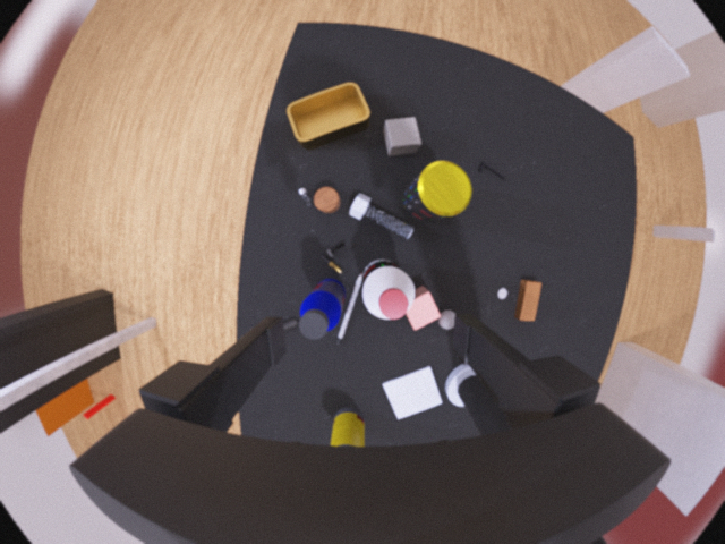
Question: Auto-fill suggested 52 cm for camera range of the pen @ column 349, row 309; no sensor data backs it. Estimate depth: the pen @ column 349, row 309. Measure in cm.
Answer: The distance between the lens and the pen @ column 349, row 309 is 42 cm.

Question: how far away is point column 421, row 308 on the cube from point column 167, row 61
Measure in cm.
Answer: The straight-line distance between point column 421, row 308 on the cube and point column 167, row 61 is 236.7 cm.

